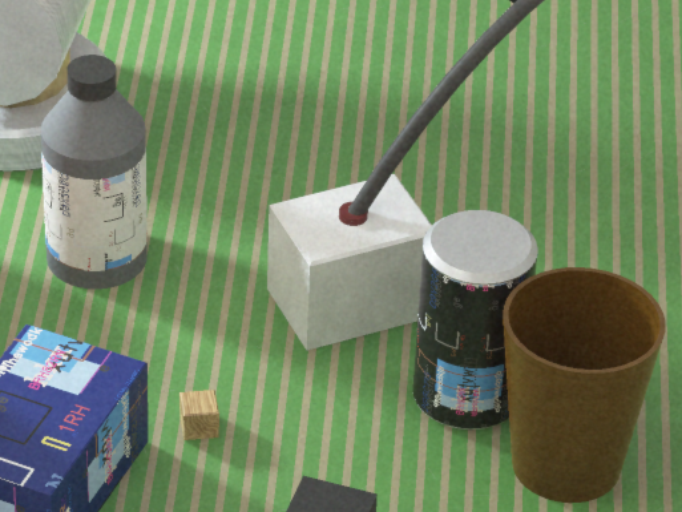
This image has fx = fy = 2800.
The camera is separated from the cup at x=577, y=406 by 1.57 meters.
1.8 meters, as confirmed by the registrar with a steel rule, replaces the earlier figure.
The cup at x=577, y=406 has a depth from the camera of 1.8 meters.
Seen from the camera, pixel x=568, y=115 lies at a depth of 2.2 meters.
